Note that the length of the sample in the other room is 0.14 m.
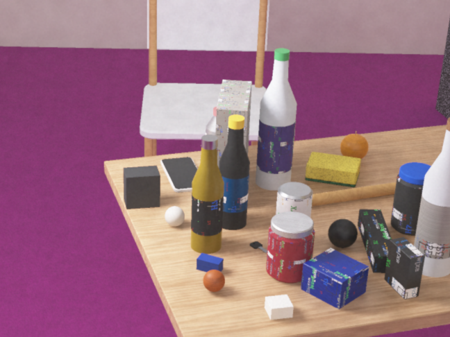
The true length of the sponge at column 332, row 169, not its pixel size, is 0.11 m.
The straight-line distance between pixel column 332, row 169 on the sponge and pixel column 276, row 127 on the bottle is 0.17 m.
